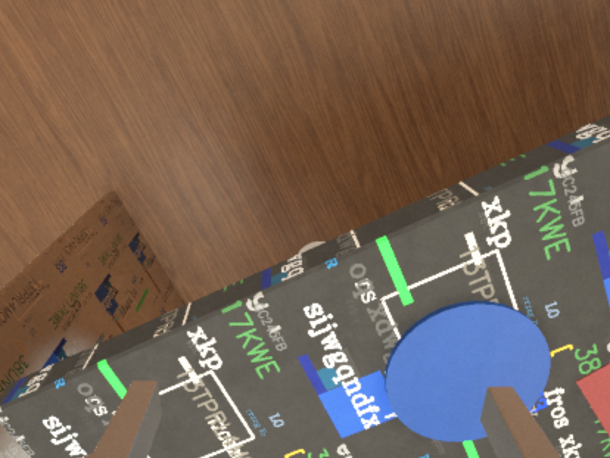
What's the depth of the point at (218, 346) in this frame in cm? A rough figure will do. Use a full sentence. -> The depth at the point at (218, 346) is 27 cm.
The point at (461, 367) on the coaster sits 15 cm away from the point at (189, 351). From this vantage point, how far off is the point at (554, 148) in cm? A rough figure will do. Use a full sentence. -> The point at (554, 148) is at a depth of 27 cm.
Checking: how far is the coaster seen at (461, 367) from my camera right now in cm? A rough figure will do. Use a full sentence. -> The coaster seen at (461, 367) has a depth from the camera of 28 cm.
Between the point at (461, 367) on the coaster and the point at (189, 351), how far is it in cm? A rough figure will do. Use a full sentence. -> A string stretched from the point at (461, 367) on the coaster to the point at (189, 351) would measure 15 cm.
